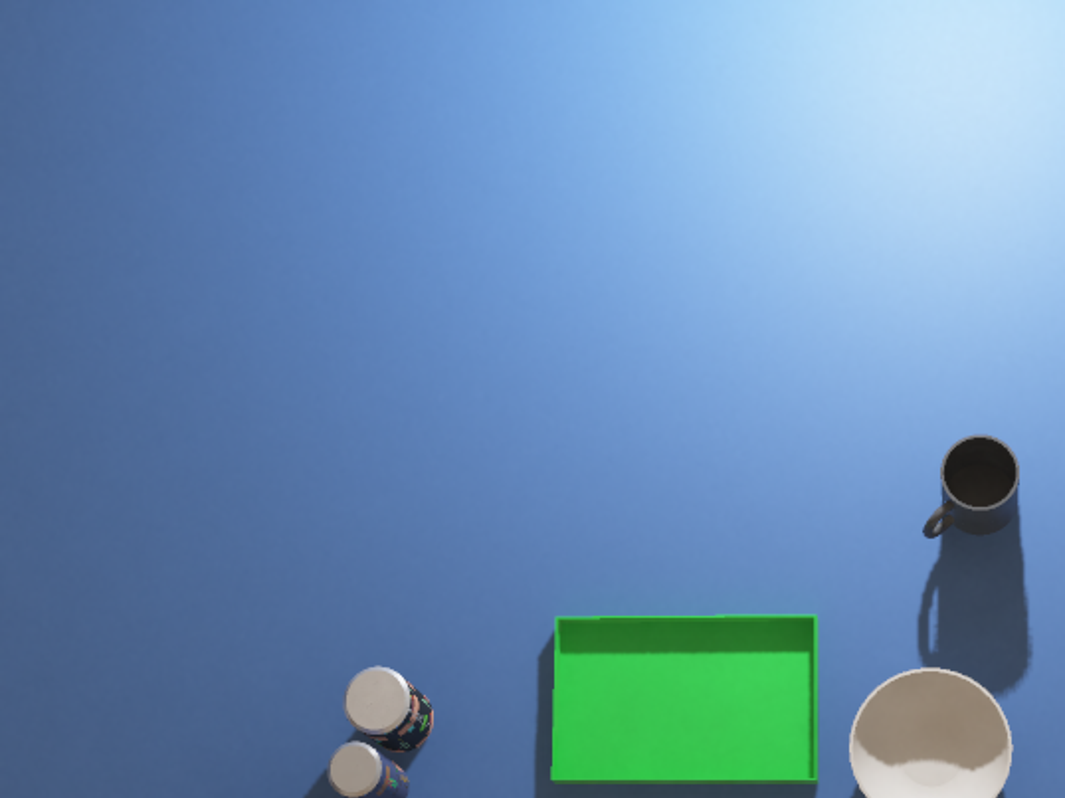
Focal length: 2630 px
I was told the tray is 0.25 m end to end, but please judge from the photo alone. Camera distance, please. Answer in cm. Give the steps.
Physical size ≈ 26.1 cm
Opposite edges: (555, 698), (816, 698)
Size in pixels = 816 - 555 = 261 px
Depth = focal length × physical size / size in pixels = 2630 × 26.1 / 261 = 263.0 cm
